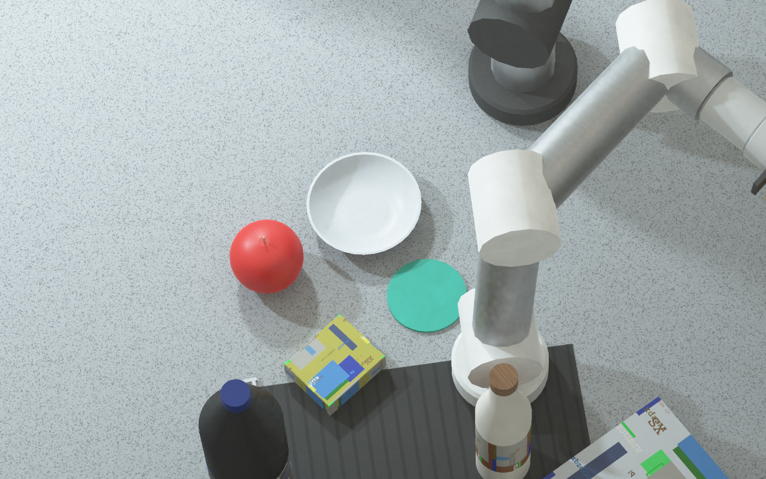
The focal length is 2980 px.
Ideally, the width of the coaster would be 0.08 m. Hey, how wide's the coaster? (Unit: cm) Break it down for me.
Distance from the camera ≈ 336.6 cm
Edges: (389, 284), (457, 304)
Span in the image = √((457 - 389)² + (304 - 284)²) = 71 px
True span = distance from the camera × span in the image / focal length = 336.6 × 71 / 2980 = 8.0 cm
